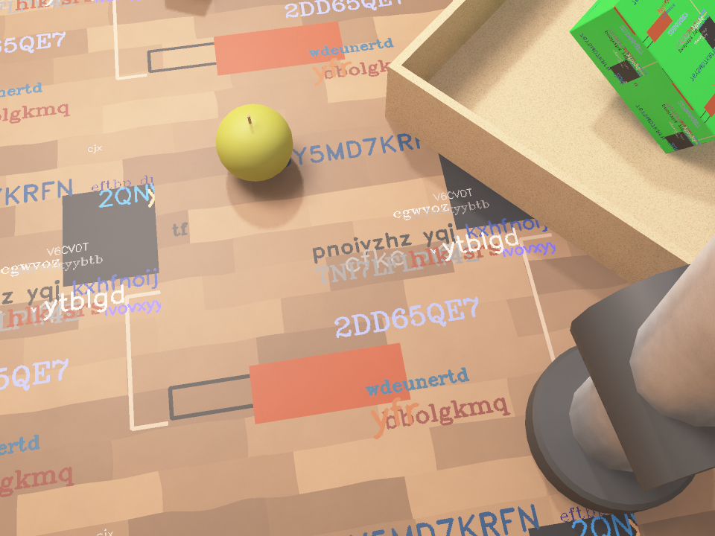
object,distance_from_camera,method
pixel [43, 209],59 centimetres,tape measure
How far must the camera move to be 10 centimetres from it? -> 49 centimetres
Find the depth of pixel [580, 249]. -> roughly 57.6 centimetres
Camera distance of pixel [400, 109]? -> roughly 60 centimetres
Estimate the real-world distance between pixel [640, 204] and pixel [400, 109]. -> roughly 20.3 centimetres
